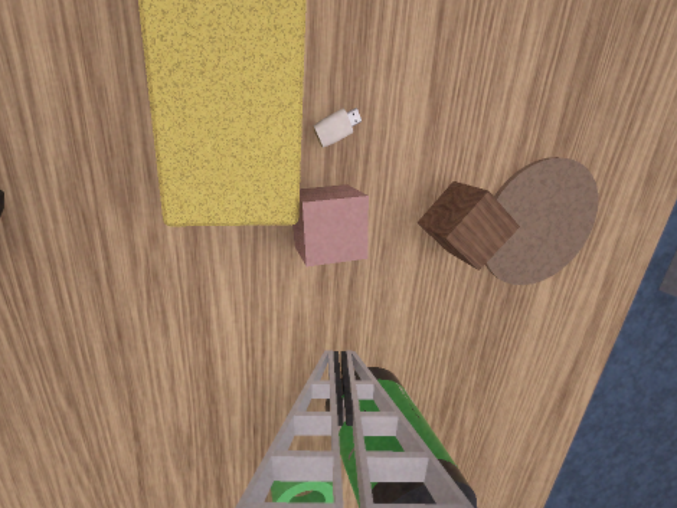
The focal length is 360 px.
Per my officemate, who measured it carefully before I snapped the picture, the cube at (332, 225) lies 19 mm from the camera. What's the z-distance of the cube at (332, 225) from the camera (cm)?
I think there's been a mix-up: it looks like 19 centimeters, not 19 mm.
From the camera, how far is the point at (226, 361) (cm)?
Depth: 23.8 centimeters.
